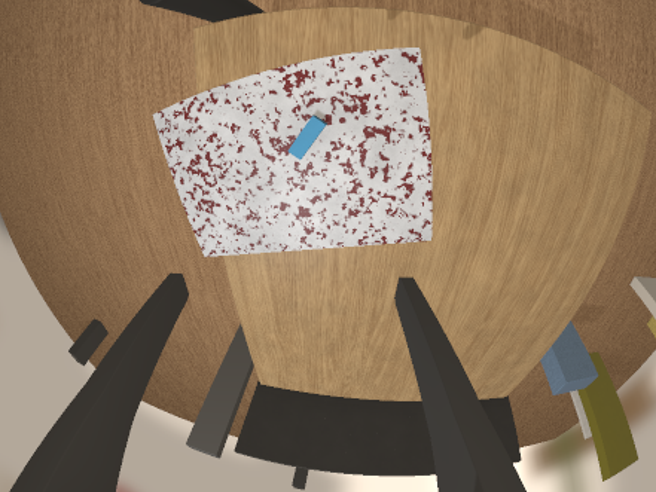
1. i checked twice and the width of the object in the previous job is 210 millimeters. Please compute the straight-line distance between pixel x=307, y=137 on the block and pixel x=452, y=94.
211 millimeters
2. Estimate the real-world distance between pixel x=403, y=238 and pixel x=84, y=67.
1821 millimeters
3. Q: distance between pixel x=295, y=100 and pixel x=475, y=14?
936 millimeters
